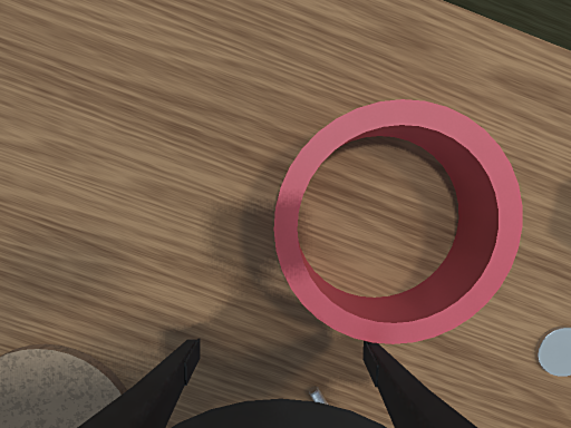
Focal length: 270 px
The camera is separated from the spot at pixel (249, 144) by 12.3 cm.
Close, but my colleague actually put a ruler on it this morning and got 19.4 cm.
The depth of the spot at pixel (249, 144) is 19.4 cm.
